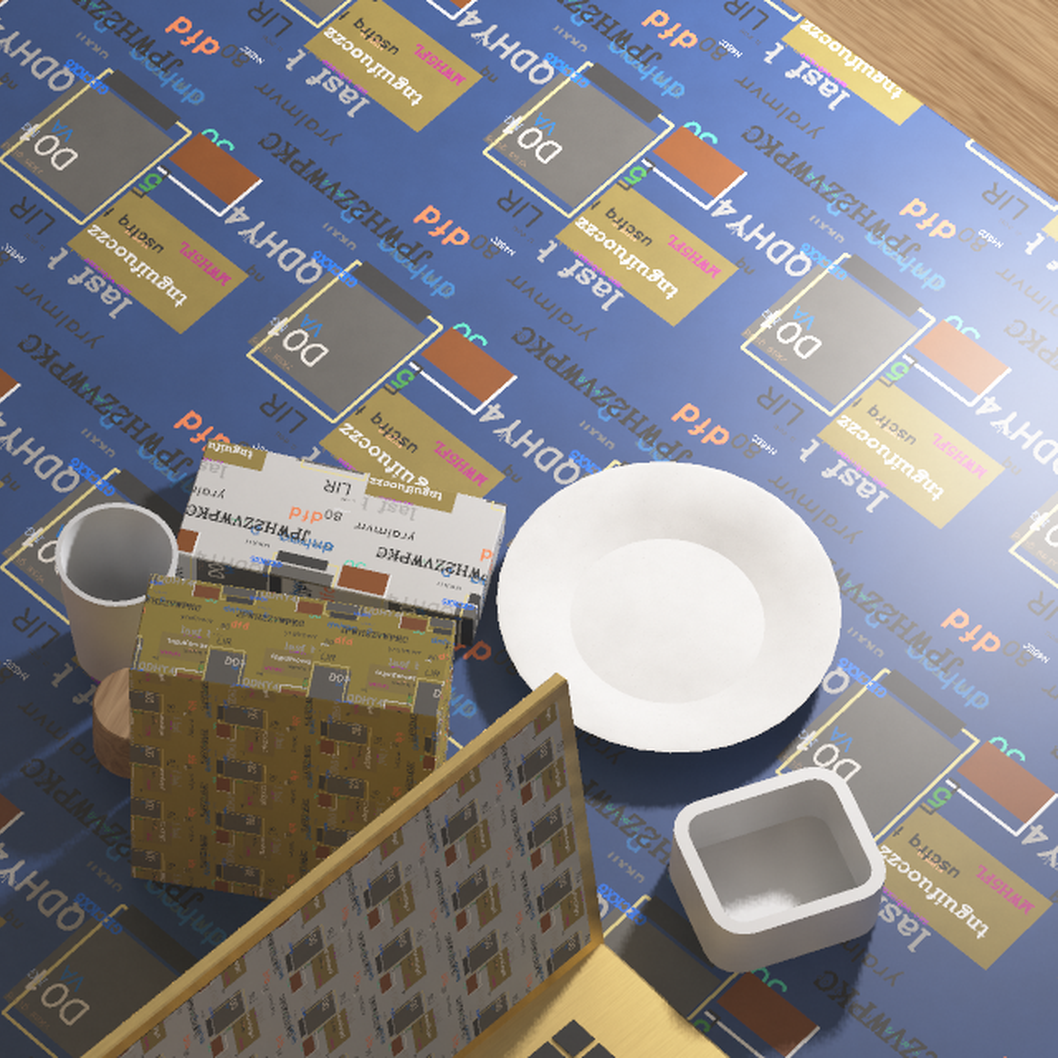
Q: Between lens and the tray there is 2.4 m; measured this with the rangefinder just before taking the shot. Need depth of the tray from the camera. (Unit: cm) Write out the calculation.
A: Depth ≈ 240.0 cm (your figure)
There's nothing to calculate: the depth is 240.0 cm.
